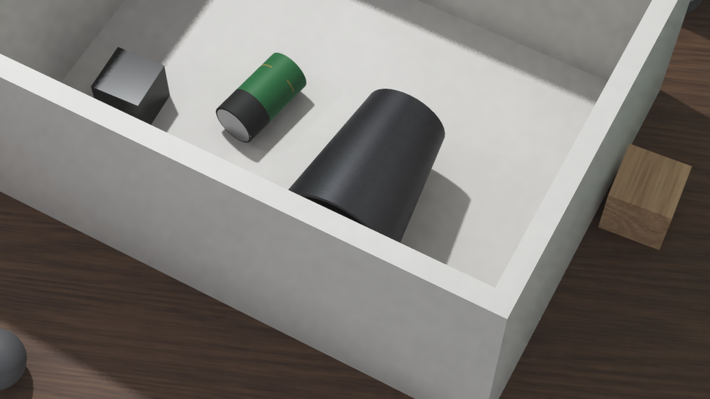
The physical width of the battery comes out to 32 mm.
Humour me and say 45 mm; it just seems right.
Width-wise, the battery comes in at 32 mm.
